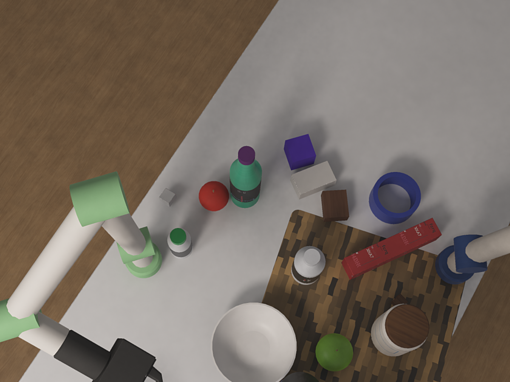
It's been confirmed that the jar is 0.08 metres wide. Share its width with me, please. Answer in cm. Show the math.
Real span ≈ 8.0 cm, as given
Answer: 8.0 cm
